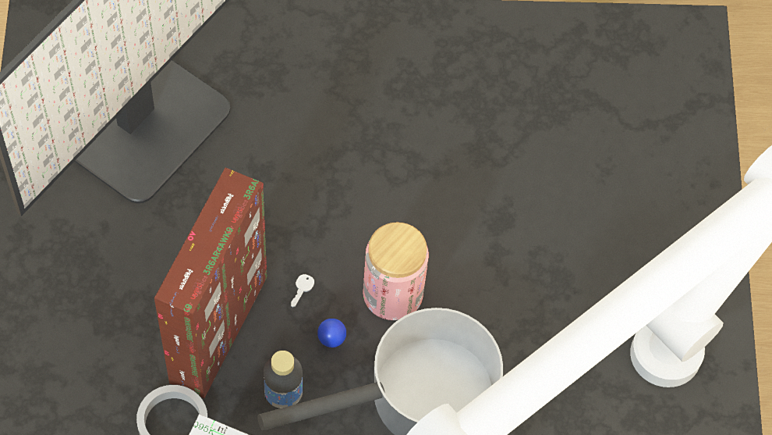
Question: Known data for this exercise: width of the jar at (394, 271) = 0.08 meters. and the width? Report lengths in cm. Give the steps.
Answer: Real size ~ 8.0 cm, as given
No estimate is needed, so the answer is 8.0 cm.
